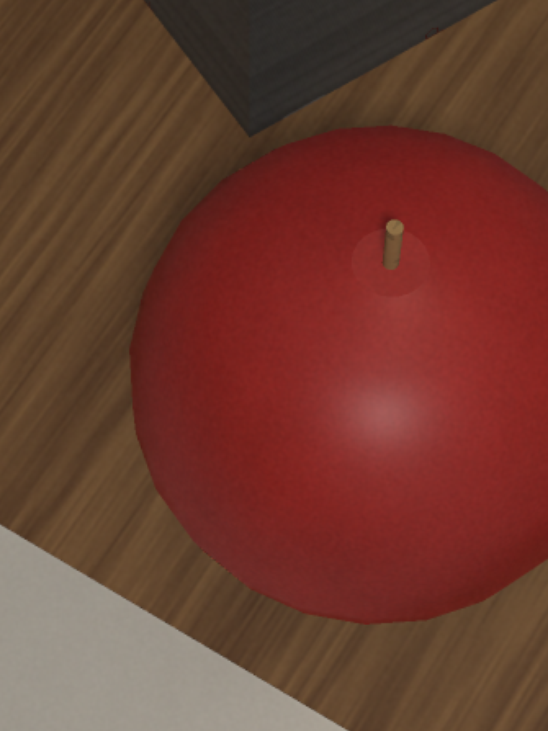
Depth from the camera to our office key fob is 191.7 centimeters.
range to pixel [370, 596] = 32.9 centimeters
